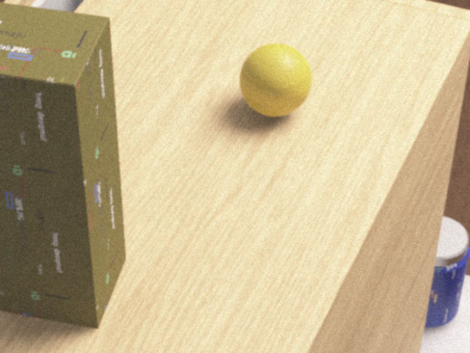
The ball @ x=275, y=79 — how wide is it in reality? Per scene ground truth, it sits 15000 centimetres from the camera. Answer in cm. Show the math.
15000 centimetres can't be right, so I'll go by the picture.
Depth: about 102.8 cm
Edges: (240, 80), (311, 80)
Apparent span = 311 - 240 = 71 px
Focal length: about 1330 px
Physical span = depth * apparent span / focal length = 102.8 * 71 / 1330 = 5.5 cm
